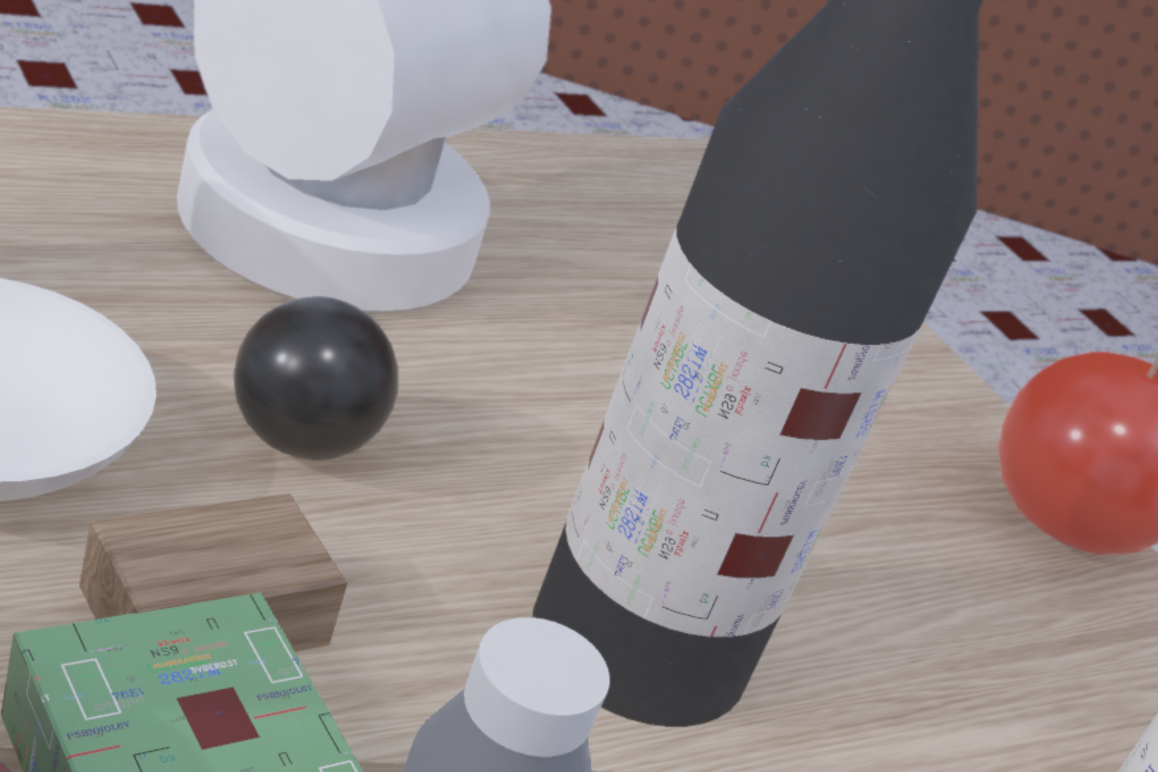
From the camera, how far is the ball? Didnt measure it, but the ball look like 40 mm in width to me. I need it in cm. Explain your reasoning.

True span ≈ 5.5 cm
Edges: (258, 320), (374, 436)
Apparent span = √((374 - 258)² + (436 - 320)²) = 164 px
Focal length ≈ 1680 px
Depth = focal length · true span / apparent span = 1680 · 5.5 / 164 = 56.3 cm
